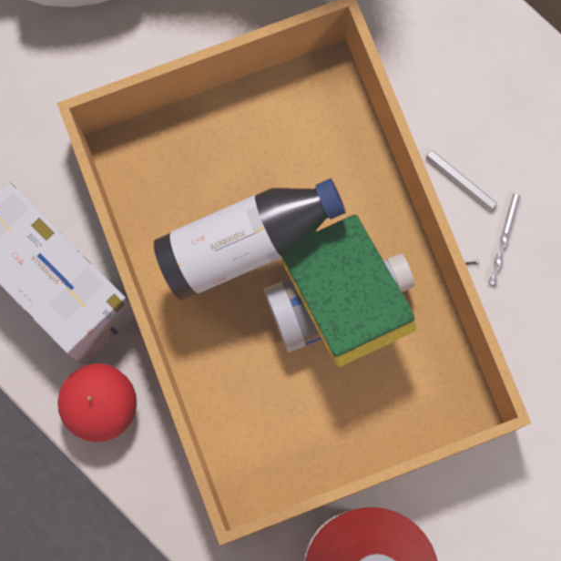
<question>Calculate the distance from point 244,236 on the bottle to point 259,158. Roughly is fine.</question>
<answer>~15 centimeters</answer>
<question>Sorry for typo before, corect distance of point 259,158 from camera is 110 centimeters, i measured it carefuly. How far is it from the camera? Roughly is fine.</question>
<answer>110 centimeters</answer>
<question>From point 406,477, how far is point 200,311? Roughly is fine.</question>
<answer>~22 centimeters</answer>
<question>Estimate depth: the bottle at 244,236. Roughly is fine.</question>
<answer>~97 centimeters</answer>
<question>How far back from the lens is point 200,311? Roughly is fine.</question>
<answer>~108 centimeters</answer>
